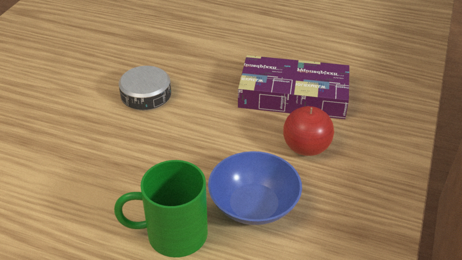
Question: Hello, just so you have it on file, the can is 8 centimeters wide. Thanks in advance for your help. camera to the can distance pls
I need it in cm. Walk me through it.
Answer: True size: about 8.0 cm (from the question)
Edge pixels: (120, 91), (170, 84)
Size in the image = sqrt((170 - 120)^2 + (91 - 84)^2) = 50 px
Focal length: about 570 px
Distance from the camera = focal length * true size / size in the image = 570 * 8.0 / 50 = 91.2 cm
